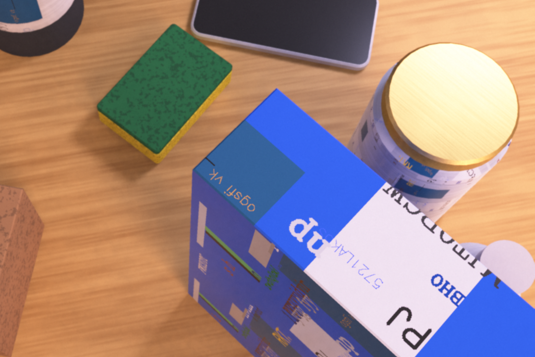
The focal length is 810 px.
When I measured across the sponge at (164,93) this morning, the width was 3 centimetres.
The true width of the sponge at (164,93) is 3 centimetres.
